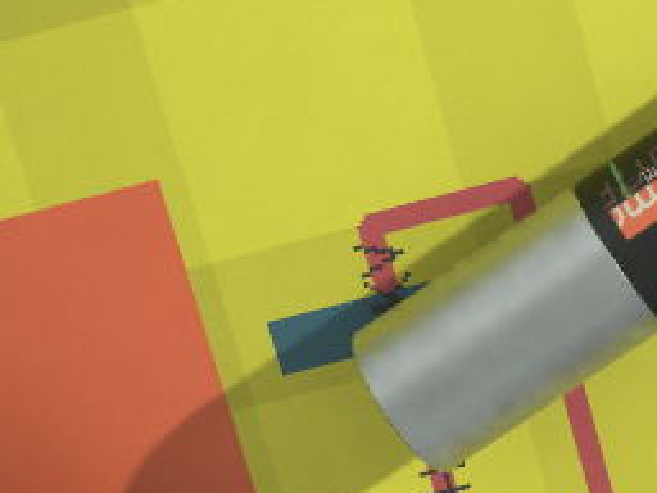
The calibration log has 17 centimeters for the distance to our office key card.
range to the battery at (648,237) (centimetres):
18.7
